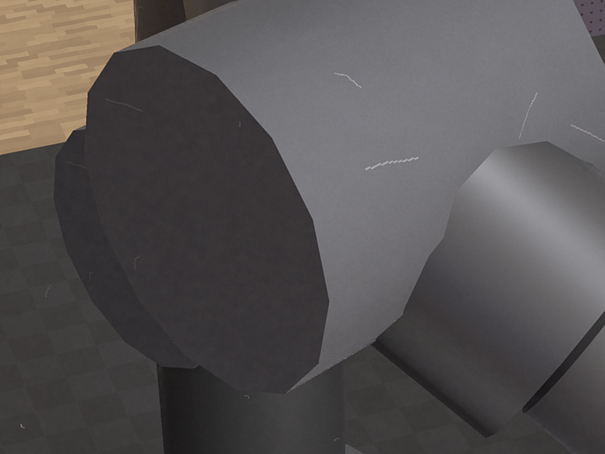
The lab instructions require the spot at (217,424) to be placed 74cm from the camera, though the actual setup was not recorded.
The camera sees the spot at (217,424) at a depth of 72cm.
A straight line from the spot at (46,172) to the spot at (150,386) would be 19cm long.
